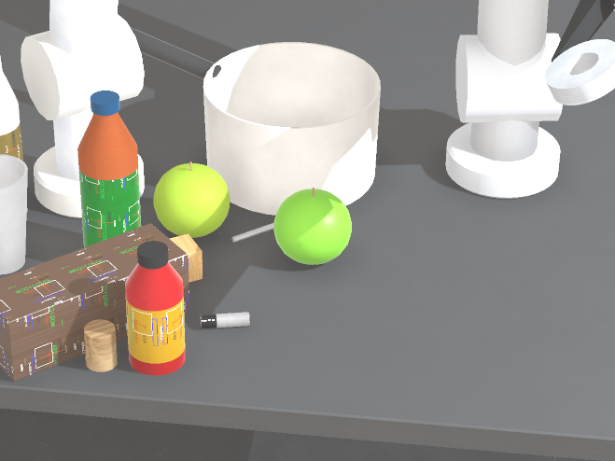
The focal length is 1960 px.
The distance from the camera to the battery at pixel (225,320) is 201cm.
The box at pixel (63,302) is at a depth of 193cm.
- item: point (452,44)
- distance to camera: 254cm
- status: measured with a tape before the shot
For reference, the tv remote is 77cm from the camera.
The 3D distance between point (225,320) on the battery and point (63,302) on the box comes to 18cm.
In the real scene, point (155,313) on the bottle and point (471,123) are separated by 52cm, point to point.
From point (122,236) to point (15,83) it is 49cm.
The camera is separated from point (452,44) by 254cm.
